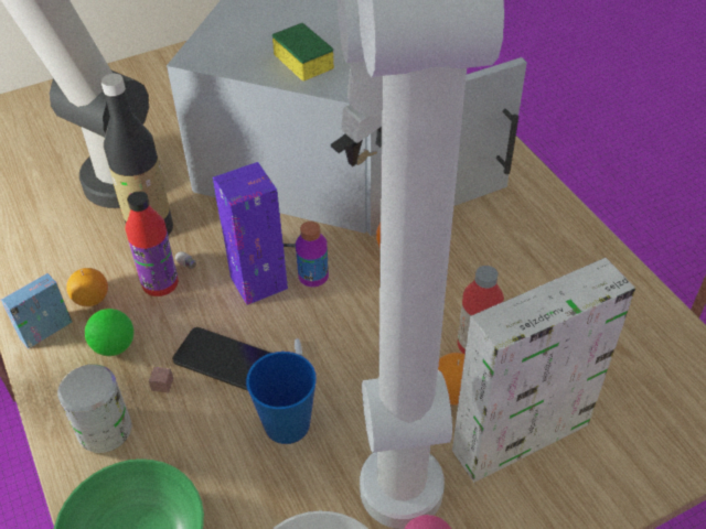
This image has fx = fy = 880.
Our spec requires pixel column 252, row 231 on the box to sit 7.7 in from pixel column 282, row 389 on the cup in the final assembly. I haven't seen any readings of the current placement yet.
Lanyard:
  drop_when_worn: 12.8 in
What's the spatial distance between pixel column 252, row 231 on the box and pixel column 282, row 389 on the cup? About 9 in.
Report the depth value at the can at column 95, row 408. Depth: 43.9 in.
